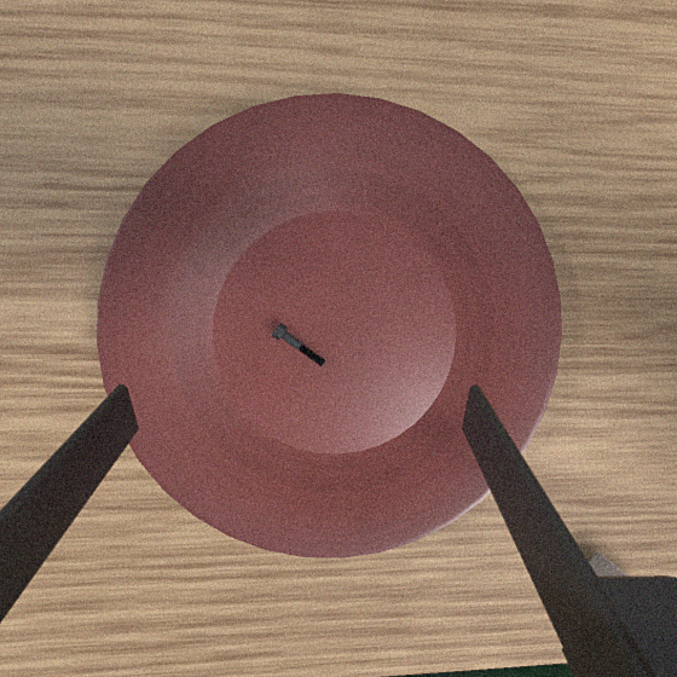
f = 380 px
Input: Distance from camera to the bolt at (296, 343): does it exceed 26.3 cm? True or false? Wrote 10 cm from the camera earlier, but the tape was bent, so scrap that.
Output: False.
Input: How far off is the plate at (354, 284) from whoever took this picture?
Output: Approx. 21.1 cm.
